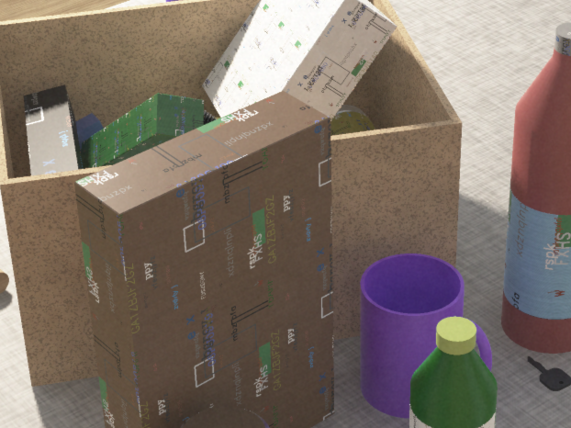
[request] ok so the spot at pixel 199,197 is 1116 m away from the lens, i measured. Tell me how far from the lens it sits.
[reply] I think there's been a mix-up: it looks like 1116 millimetres, not 1116 m.
